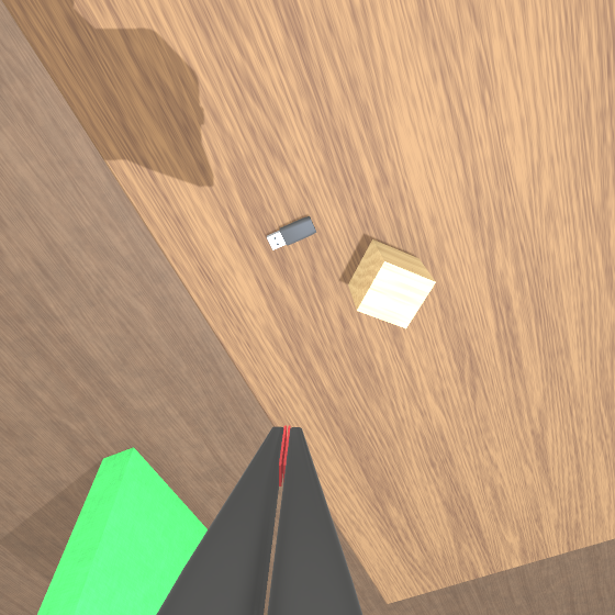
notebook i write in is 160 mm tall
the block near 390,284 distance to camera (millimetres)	336
